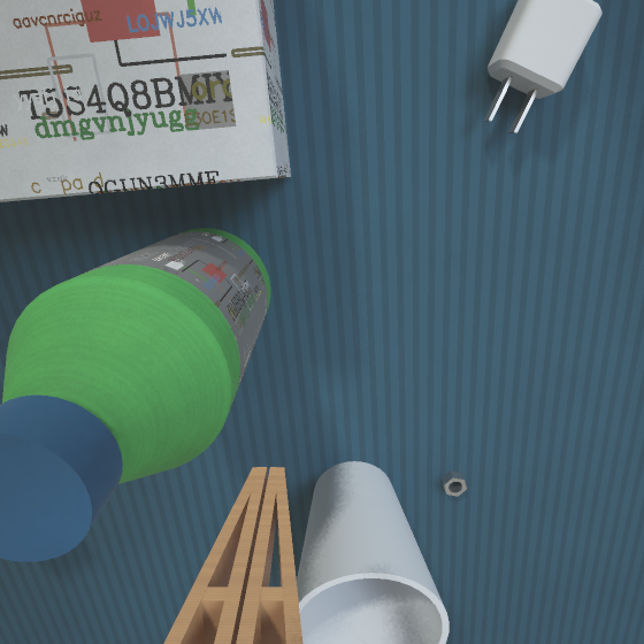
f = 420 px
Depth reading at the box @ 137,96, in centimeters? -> Roughly 12.8cm.
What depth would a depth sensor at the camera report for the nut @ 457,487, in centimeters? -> Roughly 26cm.
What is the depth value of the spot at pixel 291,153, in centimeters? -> Roughly 19.8cm.
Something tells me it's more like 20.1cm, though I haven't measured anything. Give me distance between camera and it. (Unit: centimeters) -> Roughly 19.8cm.
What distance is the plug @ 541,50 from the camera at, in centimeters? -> Roughly 16.7cm.
